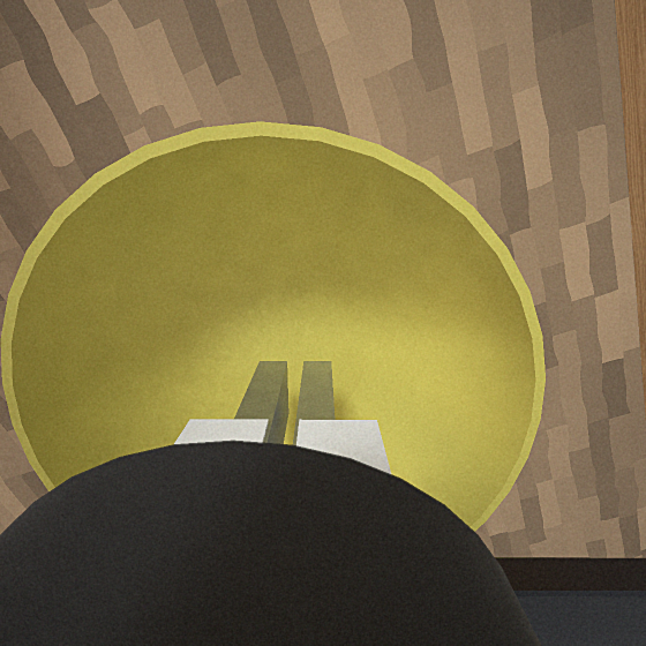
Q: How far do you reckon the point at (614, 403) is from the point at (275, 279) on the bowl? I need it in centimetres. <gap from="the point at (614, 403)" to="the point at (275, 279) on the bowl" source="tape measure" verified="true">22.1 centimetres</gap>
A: 22.1 centimetres
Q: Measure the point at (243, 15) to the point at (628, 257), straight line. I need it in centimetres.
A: Around 22.5 centimetres
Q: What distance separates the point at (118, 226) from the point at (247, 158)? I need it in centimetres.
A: Around 5.8 centimetres
